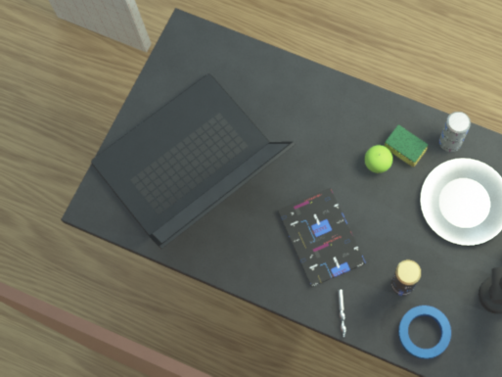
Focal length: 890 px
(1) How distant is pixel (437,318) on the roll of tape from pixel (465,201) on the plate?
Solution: 0.29 m
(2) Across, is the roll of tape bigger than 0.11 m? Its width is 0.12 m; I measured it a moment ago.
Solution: yes
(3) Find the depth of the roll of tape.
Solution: 2.13 m
